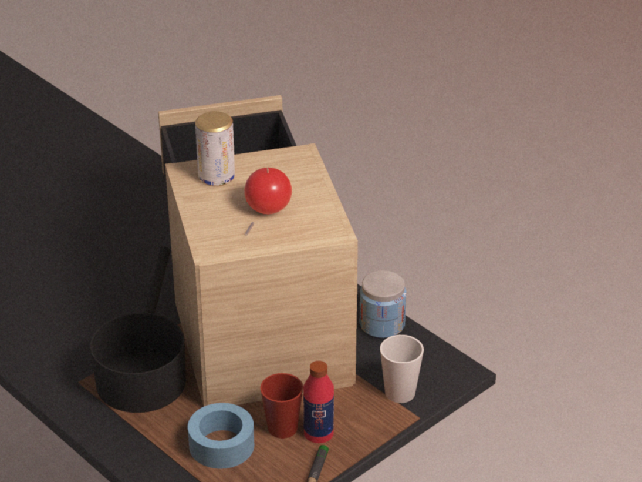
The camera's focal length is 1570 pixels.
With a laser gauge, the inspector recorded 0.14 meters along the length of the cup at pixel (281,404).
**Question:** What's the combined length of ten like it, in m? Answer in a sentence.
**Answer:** Going by the figure you gave, it's 1.4 meters.

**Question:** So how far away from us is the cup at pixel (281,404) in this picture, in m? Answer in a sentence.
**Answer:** The camera depth at the cup at pixel (281,404) is 3.34 meters.

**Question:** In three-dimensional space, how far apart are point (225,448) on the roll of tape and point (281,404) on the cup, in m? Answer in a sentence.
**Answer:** The direct distance between point (225,448) on the roll of tape and point (281,404) on the cup works out to 0.15 meters.

